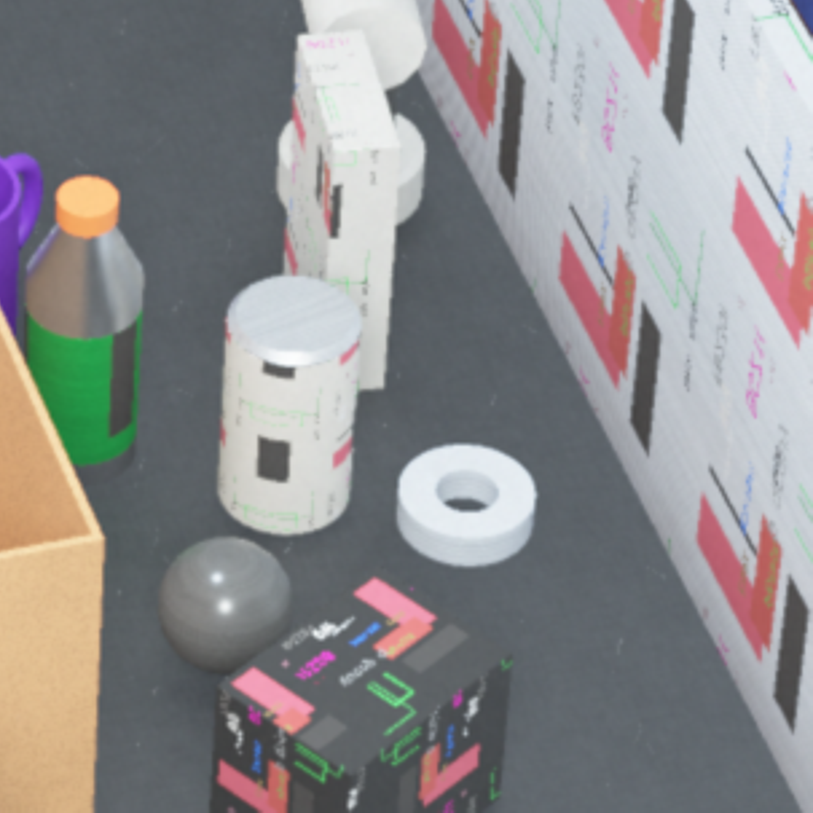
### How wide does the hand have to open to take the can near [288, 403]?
0.06m

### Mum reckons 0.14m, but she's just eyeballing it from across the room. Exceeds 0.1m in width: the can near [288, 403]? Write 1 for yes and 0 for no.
0

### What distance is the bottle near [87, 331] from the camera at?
3.6m

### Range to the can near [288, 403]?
3.58m

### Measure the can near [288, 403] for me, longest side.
0.13m

